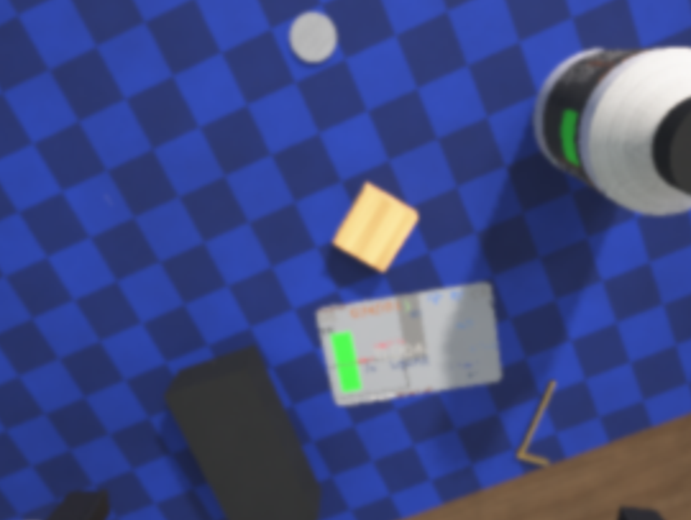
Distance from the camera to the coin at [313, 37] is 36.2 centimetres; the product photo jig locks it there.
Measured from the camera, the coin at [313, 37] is 36.2 centimetres away.
